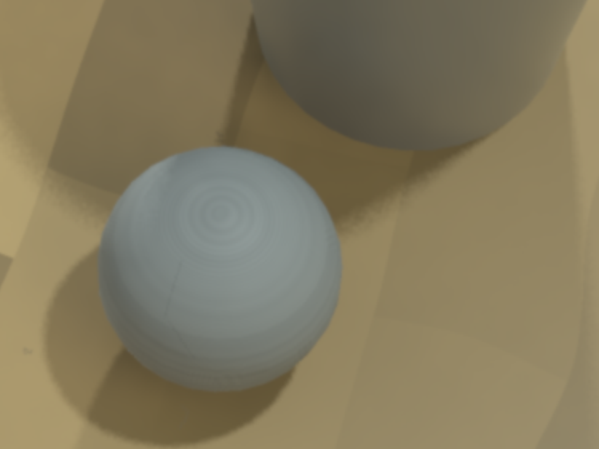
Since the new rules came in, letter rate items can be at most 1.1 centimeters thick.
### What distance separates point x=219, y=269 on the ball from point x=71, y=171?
Around 5.8 centimeters.

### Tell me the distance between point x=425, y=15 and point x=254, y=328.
Around 5.6 centimeters.

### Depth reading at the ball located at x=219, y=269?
Around 55.9 centimeters.

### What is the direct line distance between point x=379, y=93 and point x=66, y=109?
Around 5.9 centimeters.

